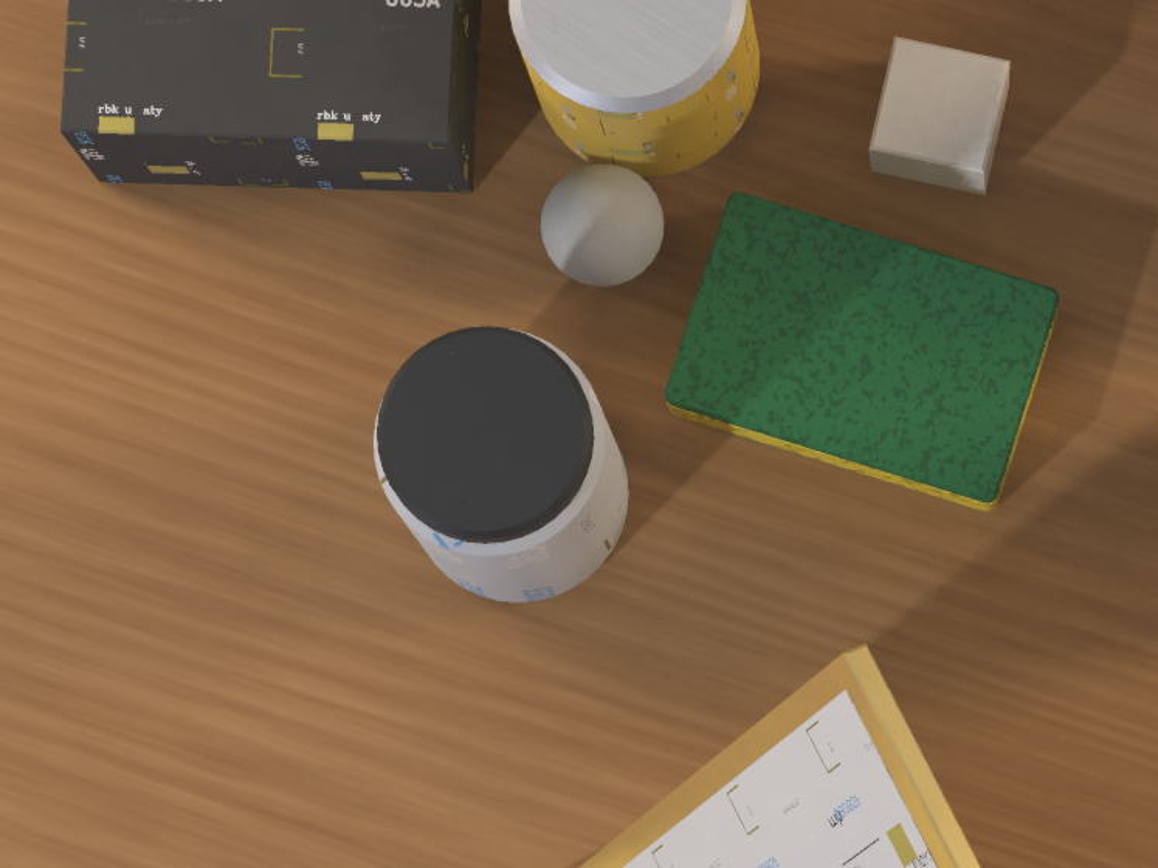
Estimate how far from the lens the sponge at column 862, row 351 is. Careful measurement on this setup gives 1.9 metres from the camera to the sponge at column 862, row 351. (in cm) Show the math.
Depth = 190.0 cm (given)
There's nothing to calculate: the depth is 190.0 cm.
